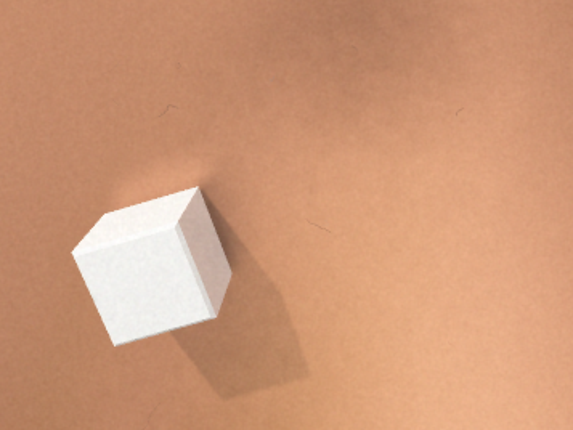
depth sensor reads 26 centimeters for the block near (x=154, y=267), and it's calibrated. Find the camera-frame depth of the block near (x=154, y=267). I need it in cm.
26 centimeters
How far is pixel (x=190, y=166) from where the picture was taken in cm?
29 centimeters
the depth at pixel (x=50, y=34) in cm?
27 centimeters
